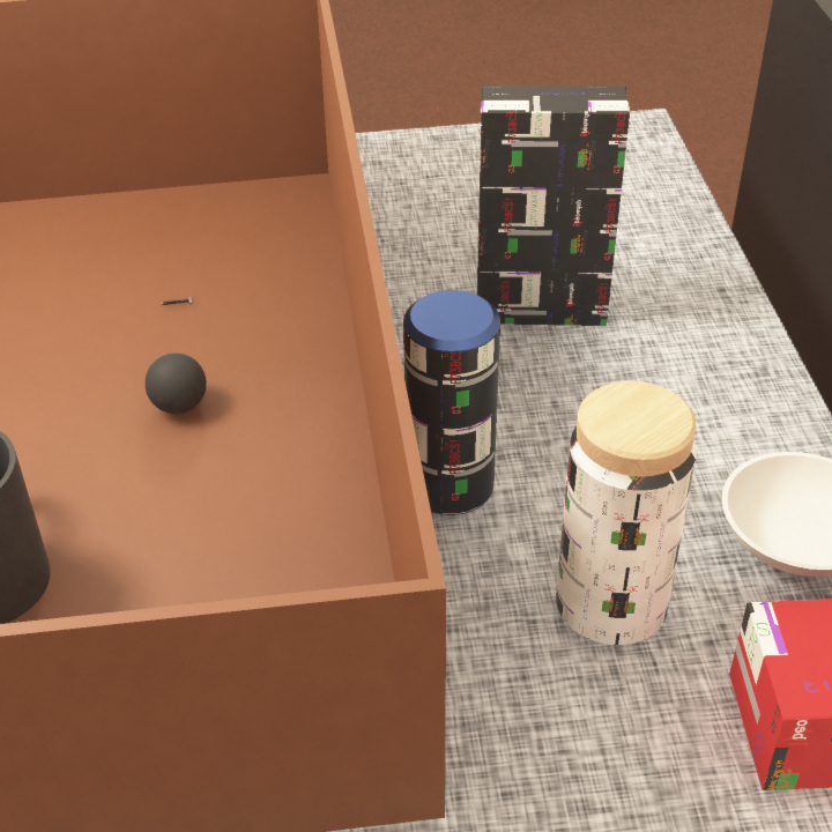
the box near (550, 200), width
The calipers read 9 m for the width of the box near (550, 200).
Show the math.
9 m can't be right, so I'll go by the picture.
Depth ≈ 83.7 cm
Edge pixels: (480, 203), (618, 206)
Size in pixels = √((618 - 480)² + (206 - 203)²) = 138 px
Focal length ≈ 1280 px
Actual size = depth × size in pixels / focal length = 83.7 × 138 / 1280 = 9.0 cm
